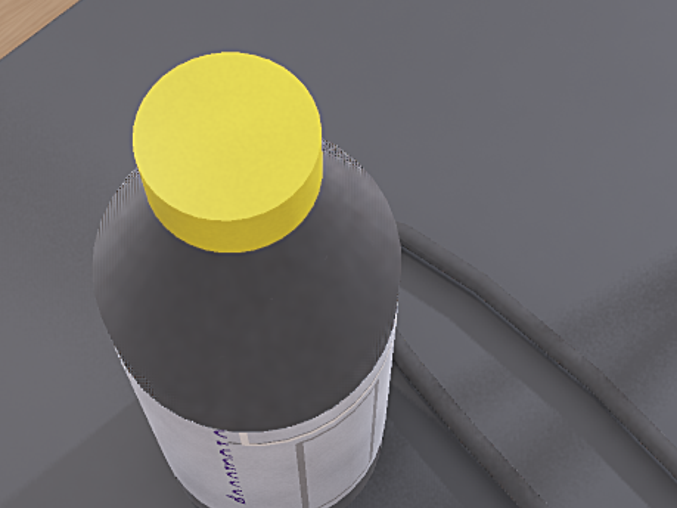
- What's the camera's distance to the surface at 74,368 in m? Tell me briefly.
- About 0.384 metres from the camera.
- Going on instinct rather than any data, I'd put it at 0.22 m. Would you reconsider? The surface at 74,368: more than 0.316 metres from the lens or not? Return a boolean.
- True
